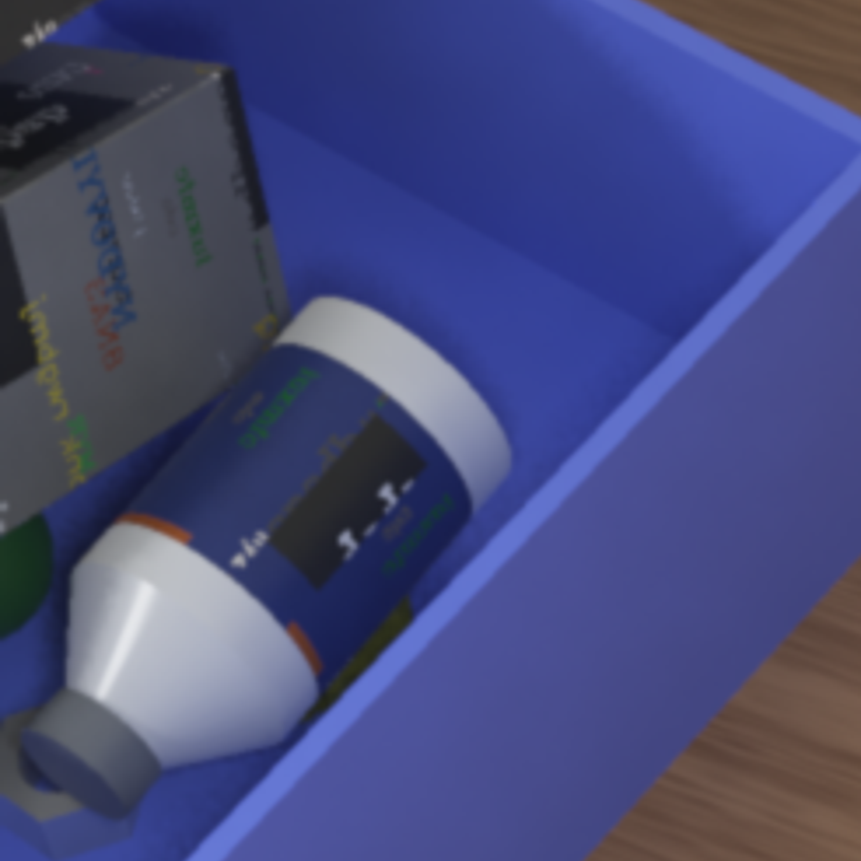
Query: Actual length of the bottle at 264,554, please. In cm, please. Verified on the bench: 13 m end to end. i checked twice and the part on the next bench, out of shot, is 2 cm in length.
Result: About 13 cm, going by the photo. Is 13 m a typo?
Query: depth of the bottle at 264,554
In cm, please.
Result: It's roughly 128 cm from the lens.
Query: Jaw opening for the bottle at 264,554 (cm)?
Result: Just about 6 cm.
